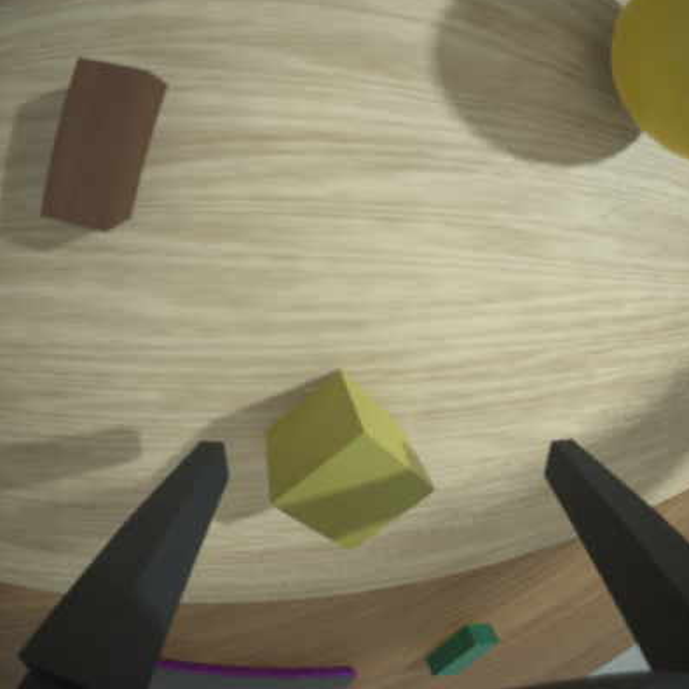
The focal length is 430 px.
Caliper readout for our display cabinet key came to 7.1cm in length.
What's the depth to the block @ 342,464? 11.3cm
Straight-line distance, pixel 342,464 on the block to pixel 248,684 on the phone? 23.8cm
